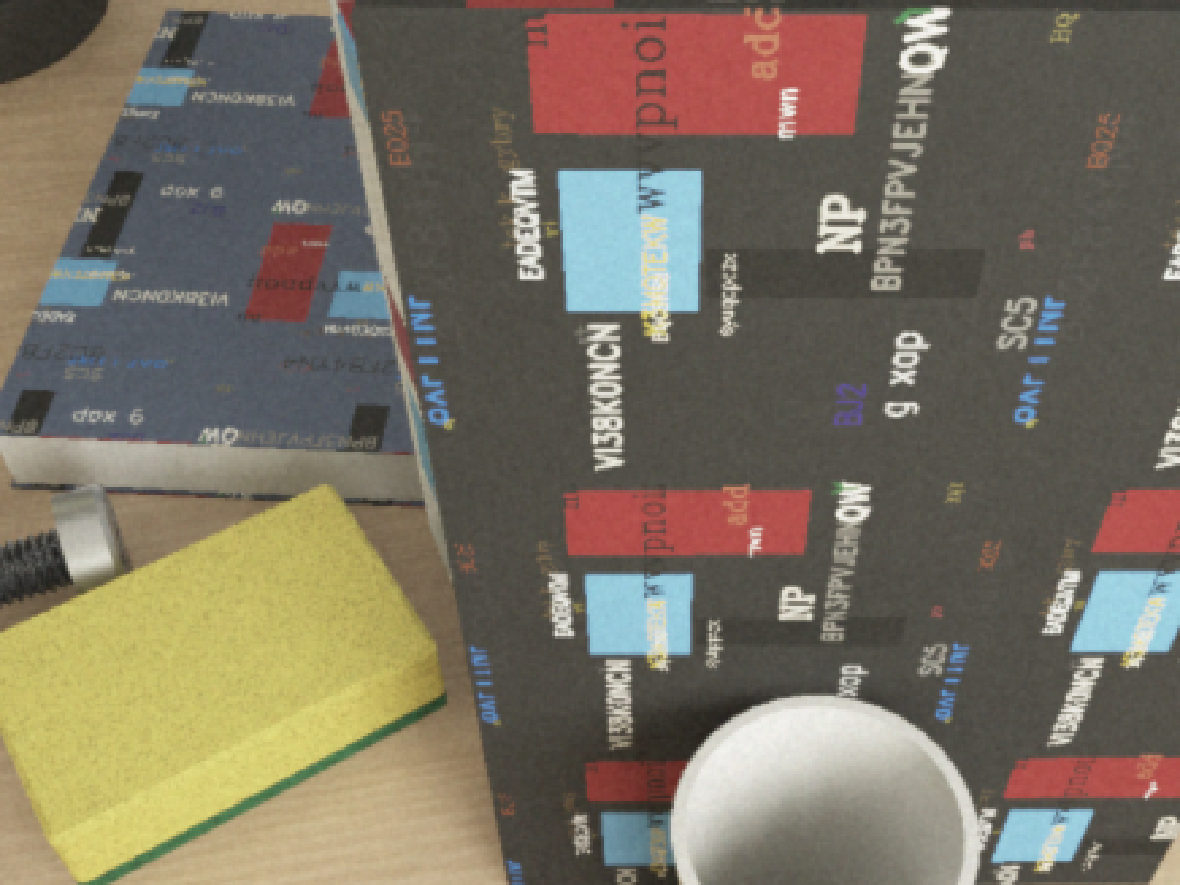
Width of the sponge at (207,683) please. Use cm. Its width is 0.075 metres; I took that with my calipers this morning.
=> 7.5 cm
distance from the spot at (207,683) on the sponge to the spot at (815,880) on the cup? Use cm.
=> ~17.3 cm
